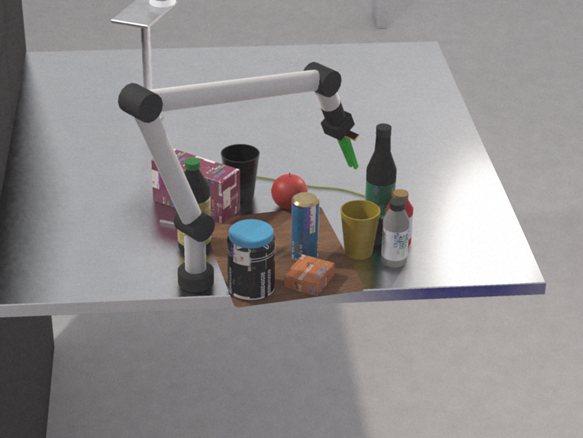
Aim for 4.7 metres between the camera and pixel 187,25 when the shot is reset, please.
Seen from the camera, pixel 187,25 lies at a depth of 6.01 metres.
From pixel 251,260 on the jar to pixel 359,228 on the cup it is 0.25 metres.
